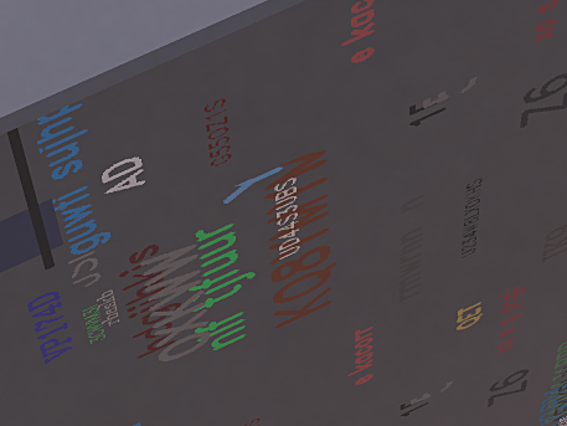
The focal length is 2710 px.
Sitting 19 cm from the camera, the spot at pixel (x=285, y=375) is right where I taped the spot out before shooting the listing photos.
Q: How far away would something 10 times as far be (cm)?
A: That would be 190 cm.
